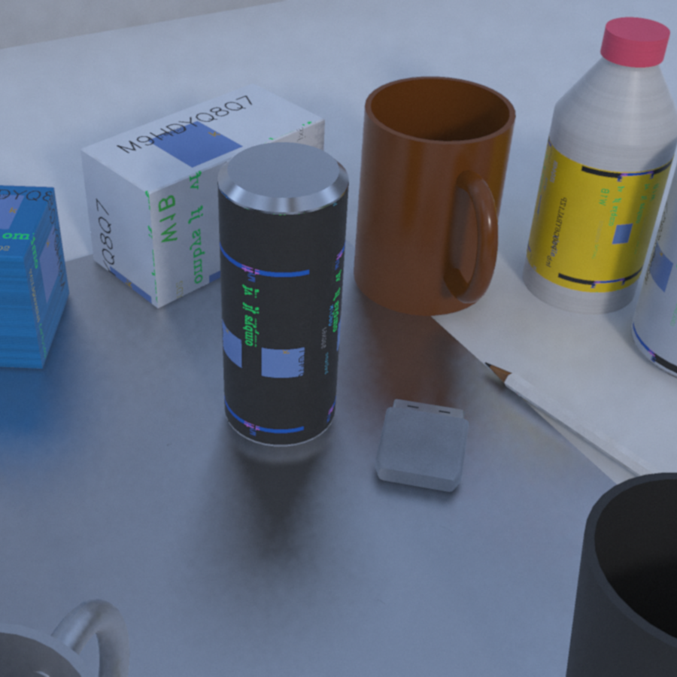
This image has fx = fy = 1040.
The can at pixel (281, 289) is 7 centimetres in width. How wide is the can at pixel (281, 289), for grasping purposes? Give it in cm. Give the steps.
Actual span = 7.0 cm, as given
Answer: 7.0 cm
